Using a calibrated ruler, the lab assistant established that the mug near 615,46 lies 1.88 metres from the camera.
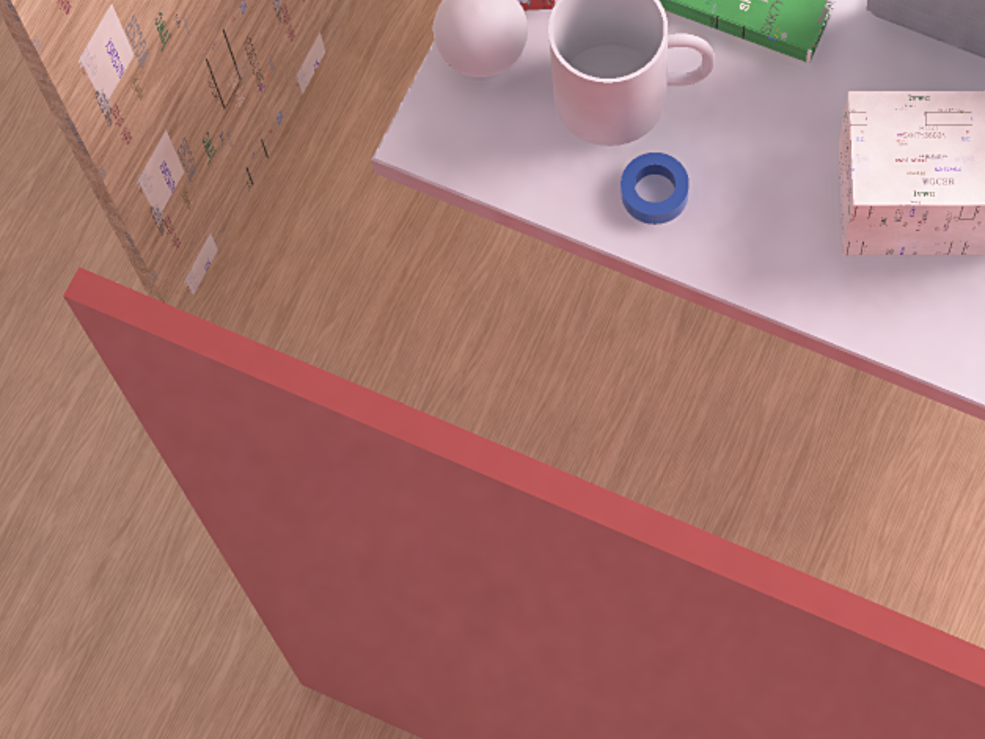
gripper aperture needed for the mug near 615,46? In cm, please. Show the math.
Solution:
Distance: about 188.0 cm (your figure)
Endpoints: (557, 4), (662, 110)
Apparent size = sqrt((662 - 557)^2 + (110 - 4)^2) = 149 px
Focal length: about 2440 px
Actual size = distance * apparent size / focal length = 188.0 * 149 / 2440 = 11.5 cm
